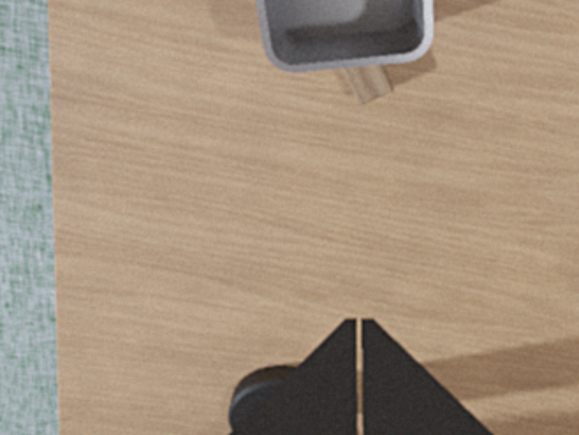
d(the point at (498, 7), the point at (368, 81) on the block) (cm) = 9
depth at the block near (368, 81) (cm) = 33
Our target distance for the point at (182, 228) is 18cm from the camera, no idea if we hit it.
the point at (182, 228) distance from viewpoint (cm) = 42
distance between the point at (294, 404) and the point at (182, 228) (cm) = 33
